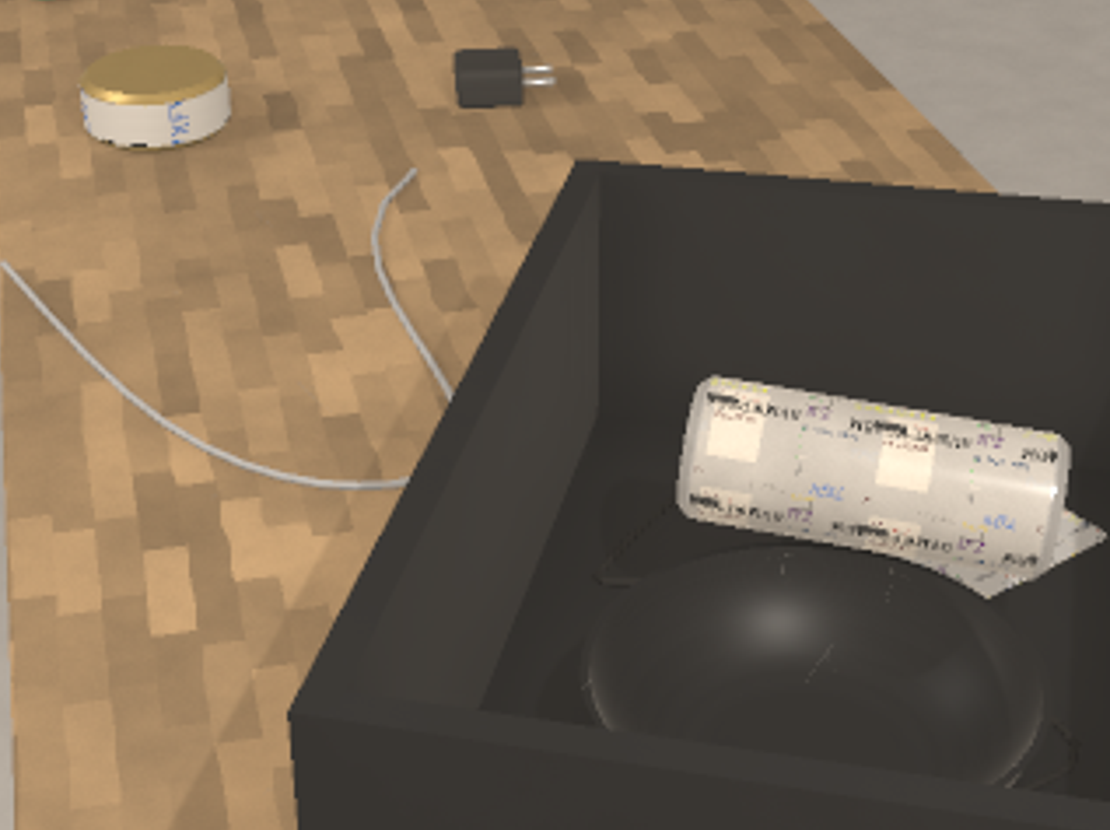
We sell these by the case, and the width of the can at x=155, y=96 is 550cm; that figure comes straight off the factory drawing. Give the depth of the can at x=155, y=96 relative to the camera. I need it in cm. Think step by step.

550cm can't be right, so I'll go by the picture.
Actual size ~ 8.3 cm
Opposite edges: (82, 98), (229, 98)
Size in the image = 229 - 82 = 147 px
Focal length ~ 2110 px
Distance = focal length * actual size / size in the image = 2110 * 8.3 / 147 = 119.1 cm
